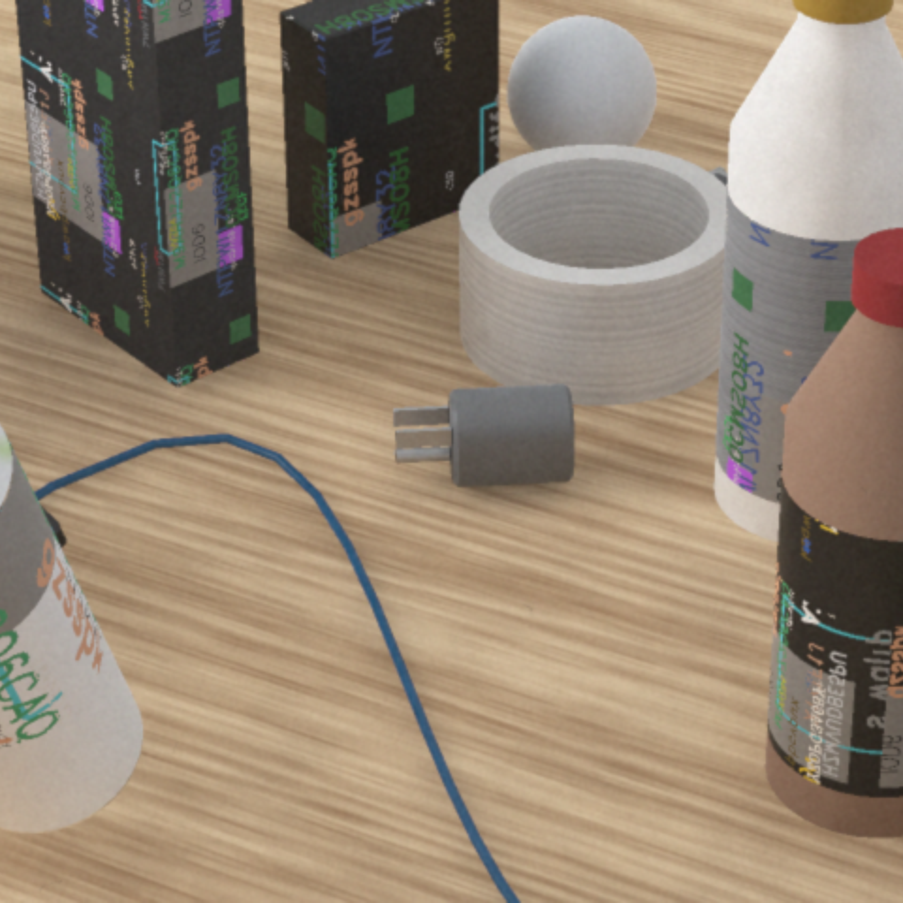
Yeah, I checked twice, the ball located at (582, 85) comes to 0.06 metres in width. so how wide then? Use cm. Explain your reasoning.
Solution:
Physical size ≈ 6.0 cm, as given
So the width is 6.0 cm.
